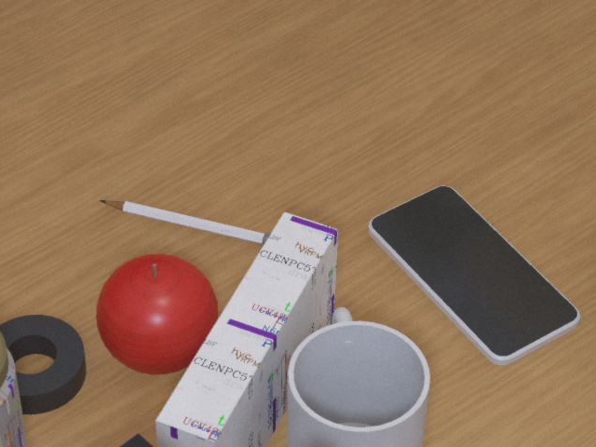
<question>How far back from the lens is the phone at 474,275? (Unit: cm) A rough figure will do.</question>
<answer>117 centimetres or so.</answer>
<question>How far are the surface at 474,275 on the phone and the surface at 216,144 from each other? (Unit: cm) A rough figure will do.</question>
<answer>Approximately 22 centimetres.</answer>
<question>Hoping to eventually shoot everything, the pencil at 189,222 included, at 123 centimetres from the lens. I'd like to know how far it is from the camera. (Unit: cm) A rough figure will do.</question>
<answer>Roughly 120 centimetres from the viewpoint.</answer>
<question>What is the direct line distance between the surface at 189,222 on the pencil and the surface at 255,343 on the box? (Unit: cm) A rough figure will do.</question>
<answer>It's about 20 centimetres.</answer>
